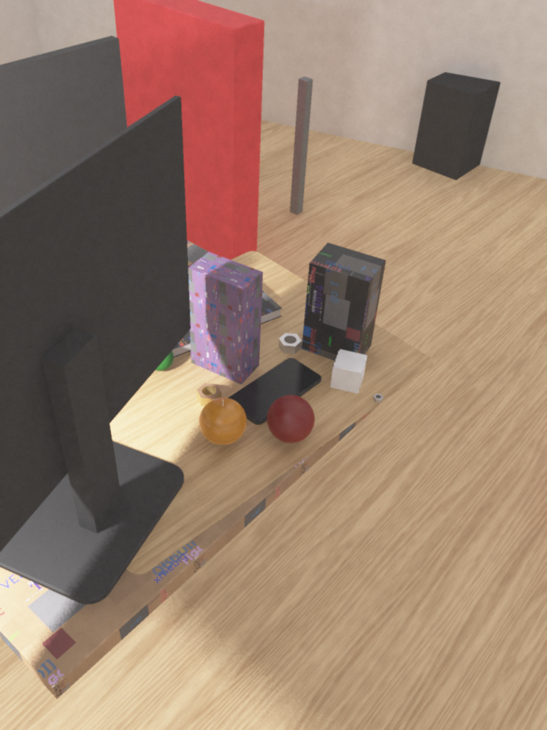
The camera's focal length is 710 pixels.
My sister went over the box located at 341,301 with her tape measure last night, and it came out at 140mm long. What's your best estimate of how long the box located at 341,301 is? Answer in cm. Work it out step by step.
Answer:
Real span = 14.0 cm (as stated)
So the length is 14.0 cm.
